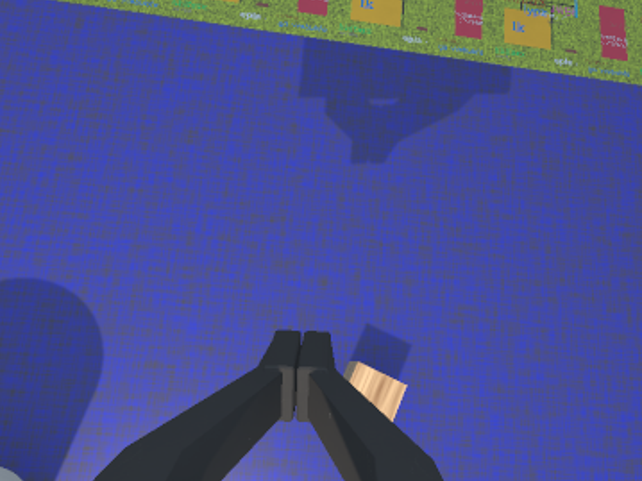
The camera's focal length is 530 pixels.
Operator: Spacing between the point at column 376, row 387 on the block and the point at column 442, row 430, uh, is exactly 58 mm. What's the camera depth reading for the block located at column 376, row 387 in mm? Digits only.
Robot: 274
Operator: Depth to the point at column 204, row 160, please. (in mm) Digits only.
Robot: 319
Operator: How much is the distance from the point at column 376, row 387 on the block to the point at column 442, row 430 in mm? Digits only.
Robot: 58
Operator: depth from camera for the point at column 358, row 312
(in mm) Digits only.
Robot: 310
